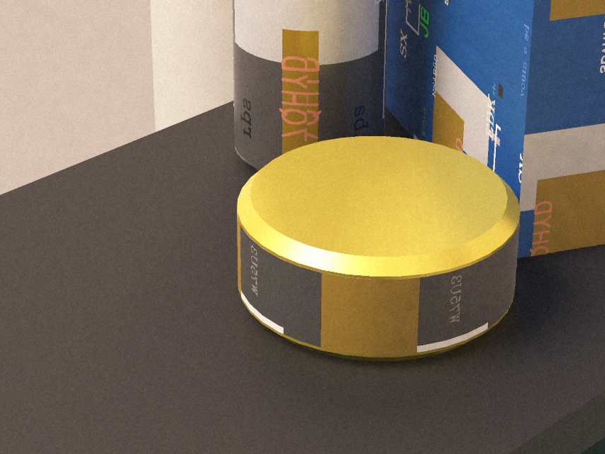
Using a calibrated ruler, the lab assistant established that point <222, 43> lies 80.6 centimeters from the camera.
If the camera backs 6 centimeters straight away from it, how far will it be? 86.6 centimeters
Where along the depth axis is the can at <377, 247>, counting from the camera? ~51.1 centimeters
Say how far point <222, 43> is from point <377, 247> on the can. ~31.3 centimeters
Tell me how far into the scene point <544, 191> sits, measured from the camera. ~56.5 centimeters
